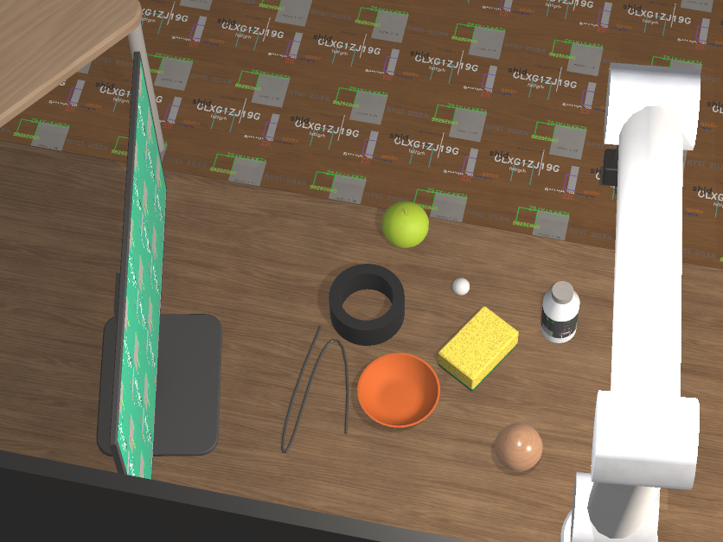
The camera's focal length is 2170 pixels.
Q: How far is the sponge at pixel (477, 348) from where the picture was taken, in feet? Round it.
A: 10 ft.
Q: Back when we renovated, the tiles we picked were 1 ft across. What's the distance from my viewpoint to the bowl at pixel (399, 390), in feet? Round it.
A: 10 ft.
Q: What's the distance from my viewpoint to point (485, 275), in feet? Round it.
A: 10 ft.
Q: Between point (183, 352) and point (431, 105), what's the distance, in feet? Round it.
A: 5 ft.
